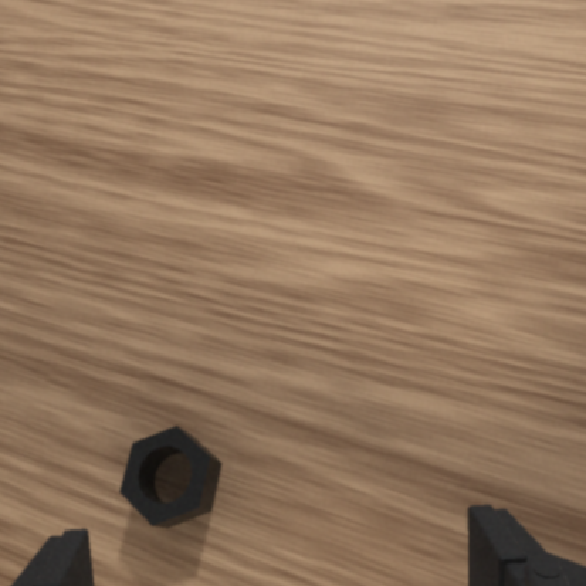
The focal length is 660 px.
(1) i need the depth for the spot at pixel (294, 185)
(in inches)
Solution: 9.6
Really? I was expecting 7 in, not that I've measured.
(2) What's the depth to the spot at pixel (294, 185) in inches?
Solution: 9.6
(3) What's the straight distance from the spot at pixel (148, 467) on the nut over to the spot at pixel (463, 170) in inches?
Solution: 5.8
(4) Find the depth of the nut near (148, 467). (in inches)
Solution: 8.1
